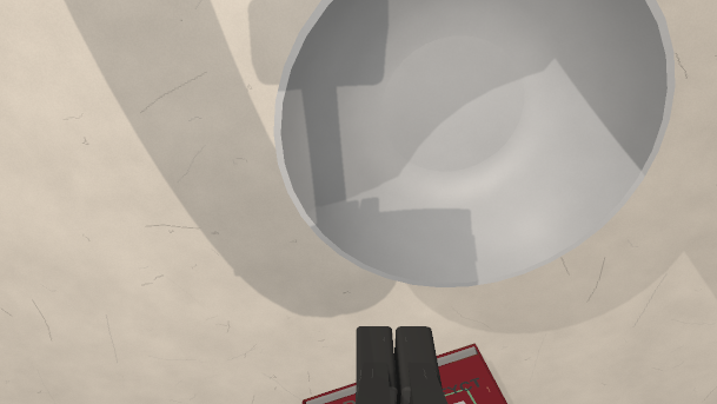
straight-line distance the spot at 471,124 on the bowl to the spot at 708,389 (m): 0.31
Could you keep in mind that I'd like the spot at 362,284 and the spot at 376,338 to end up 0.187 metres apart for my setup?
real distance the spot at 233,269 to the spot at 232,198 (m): 0.052
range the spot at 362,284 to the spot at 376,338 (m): 0.182
